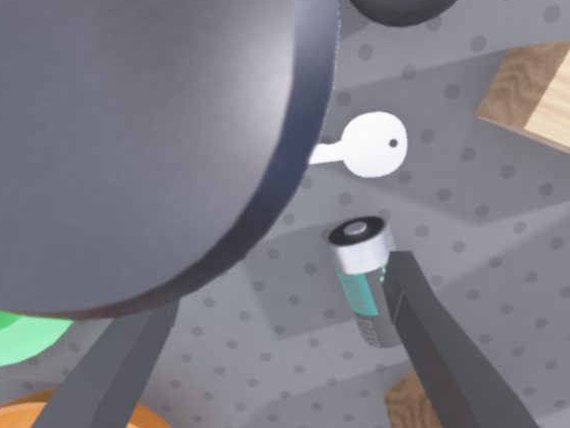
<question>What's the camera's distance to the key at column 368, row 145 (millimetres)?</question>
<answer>153</answer>
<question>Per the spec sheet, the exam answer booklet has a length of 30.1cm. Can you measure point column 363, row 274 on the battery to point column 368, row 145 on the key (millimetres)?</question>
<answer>51</answer>
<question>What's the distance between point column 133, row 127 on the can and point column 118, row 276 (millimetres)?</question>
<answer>16</answer>
